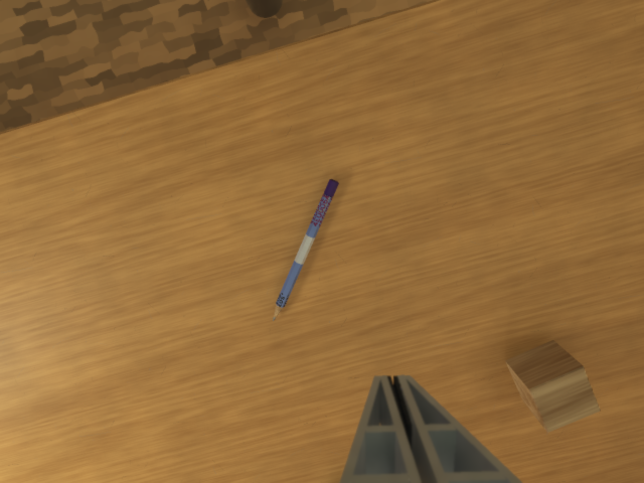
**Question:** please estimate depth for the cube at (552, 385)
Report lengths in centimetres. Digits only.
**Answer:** 36

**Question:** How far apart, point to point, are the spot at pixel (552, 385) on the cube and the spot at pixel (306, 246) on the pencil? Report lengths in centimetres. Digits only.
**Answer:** 24.3

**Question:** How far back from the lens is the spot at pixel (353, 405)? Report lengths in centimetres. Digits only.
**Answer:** 41.9

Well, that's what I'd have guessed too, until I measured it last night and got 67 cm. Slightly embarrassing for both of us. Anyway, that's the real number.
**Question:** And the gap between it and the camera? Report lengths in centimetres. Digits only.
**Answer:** 67

